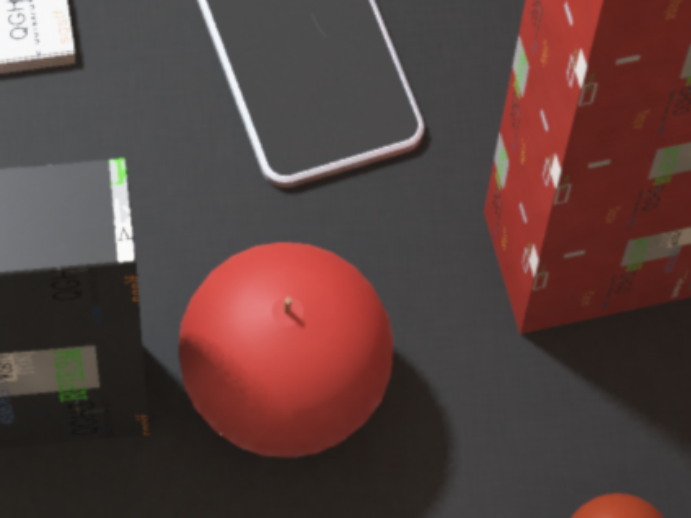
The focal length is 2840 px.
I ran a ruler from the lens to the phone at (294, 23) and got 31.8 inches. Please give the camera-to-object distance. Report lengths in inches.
31.8 inches.

